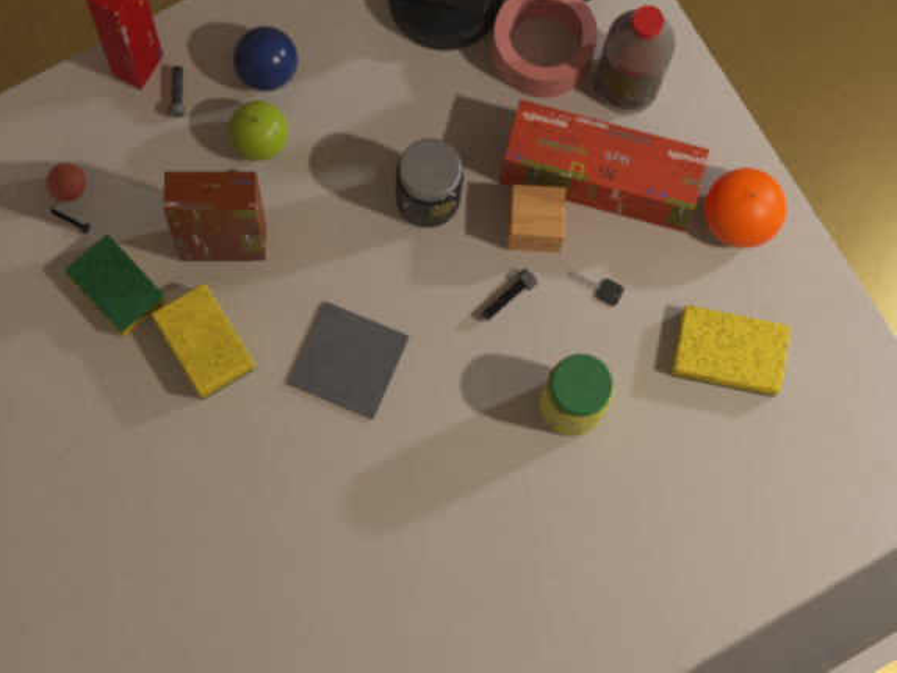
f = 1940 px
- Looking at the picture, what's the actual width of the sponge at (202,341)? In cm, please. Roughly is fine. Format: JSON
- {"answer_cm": 6}
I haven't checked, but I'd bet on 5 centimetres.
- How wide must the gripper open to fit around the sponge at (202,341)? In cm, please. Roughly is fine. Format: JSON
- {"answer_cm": 6}
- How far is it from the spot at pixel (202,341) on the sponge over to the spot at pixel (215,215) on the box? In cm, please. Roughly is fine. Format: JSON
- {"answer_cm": 15}
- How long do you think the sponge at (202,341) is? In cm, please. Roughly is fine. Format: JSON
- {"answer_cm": 10}
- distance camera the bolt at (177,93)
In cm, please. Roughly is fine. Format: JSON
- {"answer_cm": 198}
